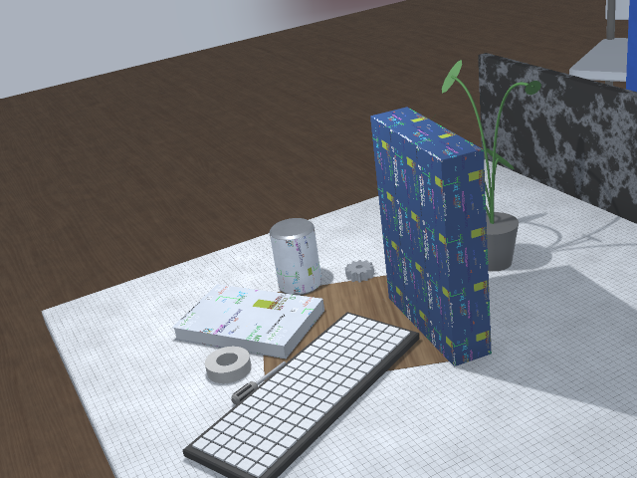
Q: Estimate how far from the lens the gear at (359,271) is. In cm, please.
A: It's roughly 138.5 cm from the lens.
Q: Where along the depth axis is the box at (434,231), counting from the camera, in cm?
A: It's about 108.4 cm away.
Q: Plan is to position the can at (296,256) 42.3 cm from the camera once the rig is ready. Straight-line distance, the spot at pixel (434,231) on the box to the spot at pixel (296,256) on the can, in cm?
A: The distance is about 31.6 cm.
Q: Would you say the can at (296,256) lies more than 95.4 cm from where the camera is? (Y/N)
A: Y
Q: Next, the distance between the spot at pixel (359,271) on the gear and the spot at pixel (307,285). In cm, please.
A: It's about 9.3 cm.
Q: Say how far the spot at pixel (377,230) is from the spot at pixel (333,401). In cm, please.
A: Close to 52.8 cm.
